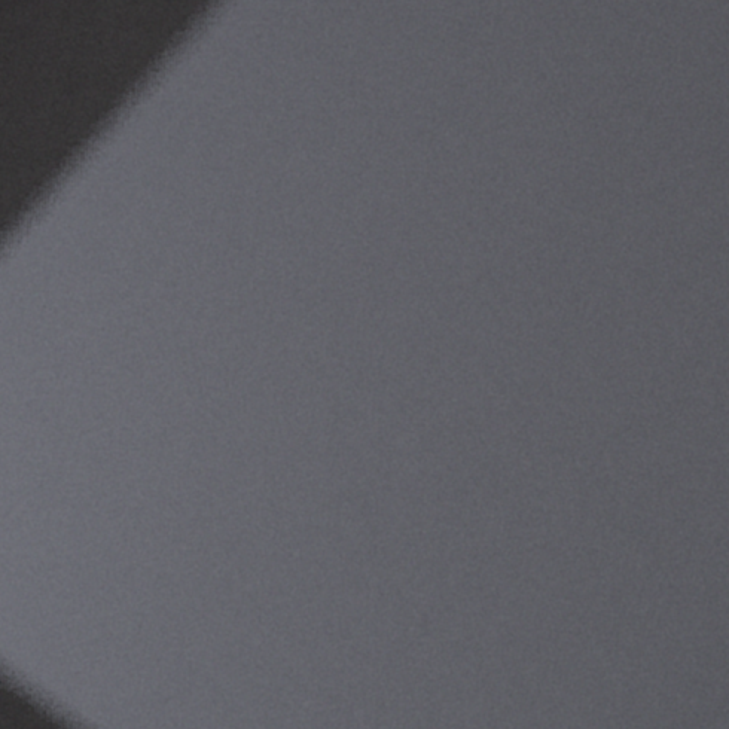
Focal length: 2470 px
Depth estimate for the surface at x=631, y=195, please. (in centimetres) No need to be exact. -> 36 cm
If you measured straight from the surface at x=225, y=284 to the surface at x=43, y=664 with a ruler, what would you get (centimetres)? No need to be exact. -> 6 cm
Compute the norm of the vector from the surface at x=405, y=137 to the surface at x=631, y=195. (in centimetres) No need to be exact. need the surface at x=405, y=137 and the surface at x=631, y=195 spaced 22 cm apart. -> 3 cm
